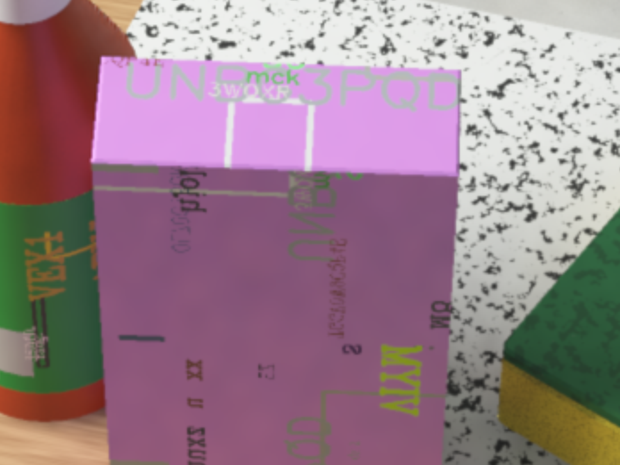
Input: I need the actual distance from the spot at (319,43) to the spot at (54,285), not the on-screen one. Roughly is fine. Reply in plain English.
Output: Straight line: 18cm.
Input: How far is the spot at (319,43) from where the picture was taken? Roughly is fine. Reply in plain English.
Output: Roughly 126cm from the viewpoint.
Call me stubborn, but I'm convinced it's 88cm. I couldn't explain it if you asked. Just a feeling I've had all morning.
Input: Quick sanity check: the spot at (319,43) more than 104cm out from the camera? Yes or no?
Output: yes
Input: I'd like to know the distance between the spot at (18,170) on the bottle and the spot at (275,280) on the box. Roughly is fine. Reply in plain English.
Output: Just about 8cm.
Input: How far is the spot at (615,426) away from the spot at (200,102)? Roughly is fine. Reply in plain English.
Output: Around 18cm, point to point.
